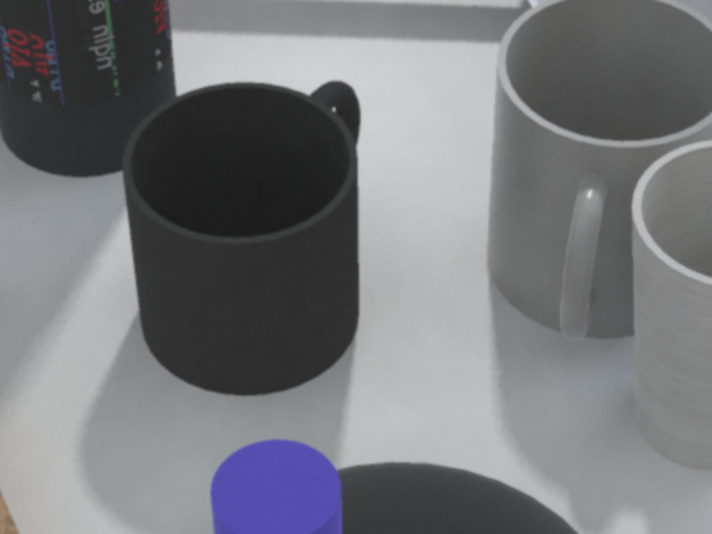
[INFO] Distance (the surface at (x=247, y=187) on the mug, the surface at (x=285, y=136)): 0.034 m.
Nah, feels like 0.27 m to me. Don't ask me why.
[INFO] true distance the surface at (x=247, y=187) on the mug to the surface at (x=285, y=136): 0.034 m.
